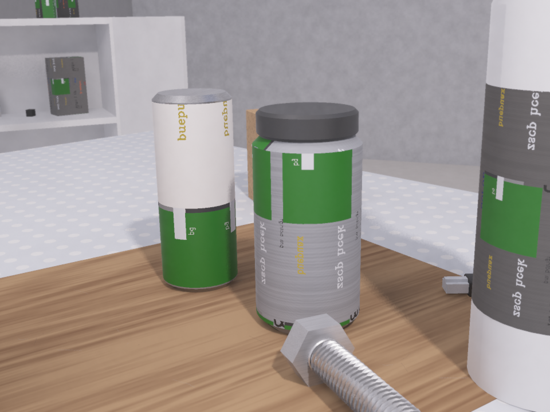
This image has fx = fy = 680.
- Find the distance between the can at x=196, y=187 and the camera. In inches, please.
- 17.5 inches
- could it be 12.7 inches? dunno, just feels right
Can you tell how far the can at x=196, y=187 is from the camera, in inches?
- 17.5 inches
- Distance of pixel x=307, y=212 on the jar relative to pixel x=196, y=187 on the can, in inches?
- 3.9 inches
